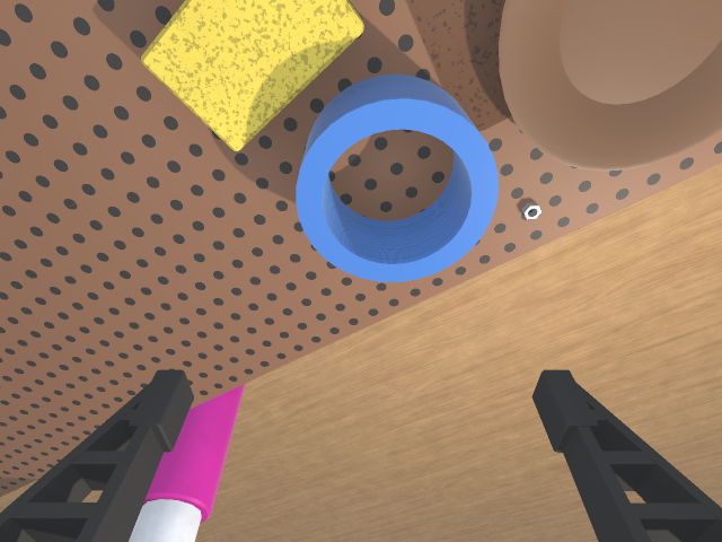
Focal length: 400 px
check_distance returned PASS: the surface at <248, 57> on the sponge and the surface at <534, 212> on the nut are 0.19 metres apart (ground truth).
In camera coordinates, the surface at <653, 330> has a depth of 1.26 metres.
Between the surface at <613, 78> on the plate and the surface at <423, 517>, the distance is 2.33 metres.
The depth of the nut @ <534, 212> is 0.26 metres.
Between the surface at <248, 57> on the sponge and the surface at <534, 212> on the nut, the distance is 0.19 metres.
